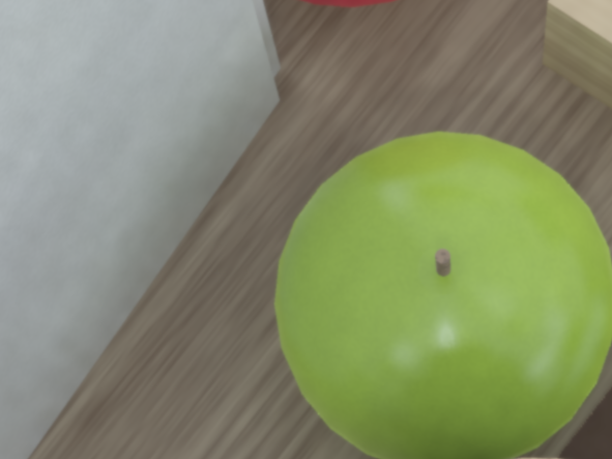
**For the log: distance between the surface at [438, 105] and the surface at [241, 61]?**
I get 55 millimetres.

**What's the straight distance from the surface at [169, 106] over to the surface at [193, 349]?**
Roughly 72 millimetres.

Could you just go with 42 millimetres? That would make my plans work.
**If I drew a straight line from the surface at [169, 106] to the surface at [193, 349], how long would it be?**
72 millimetres

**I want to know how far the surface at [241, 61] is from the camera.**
Approximately 450 millimetres.

